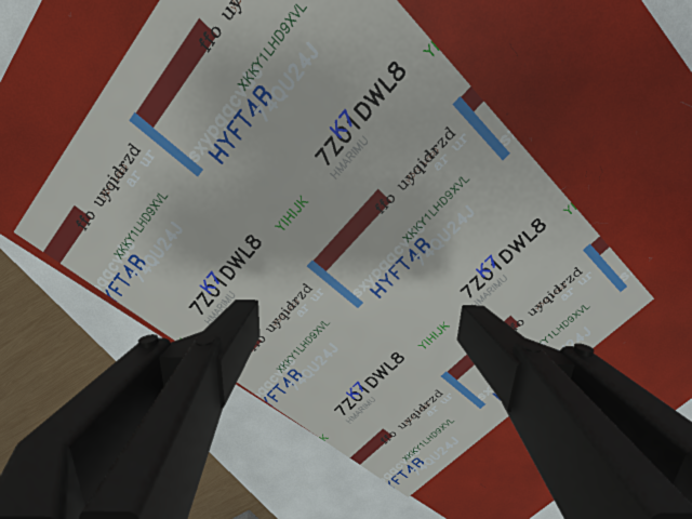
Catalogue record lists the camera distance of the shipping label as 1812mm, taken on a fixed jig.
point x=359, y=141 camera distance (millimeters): 151
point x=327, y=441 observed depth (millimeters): 203
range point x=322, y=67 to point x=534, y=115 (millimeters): 108
